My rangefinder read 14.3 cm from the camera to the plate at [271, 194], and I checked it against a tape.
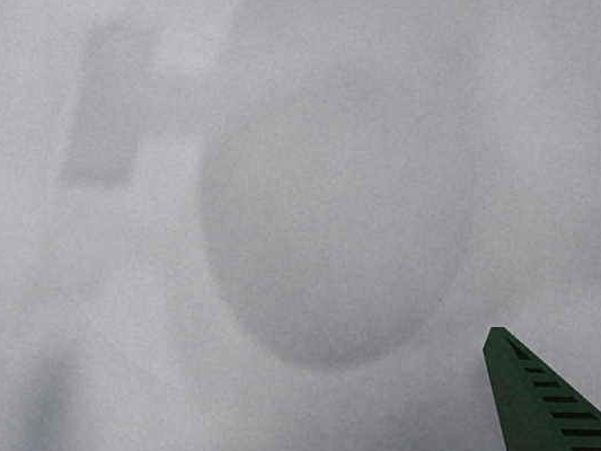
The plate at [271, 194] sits 14.3 cm from the camera.
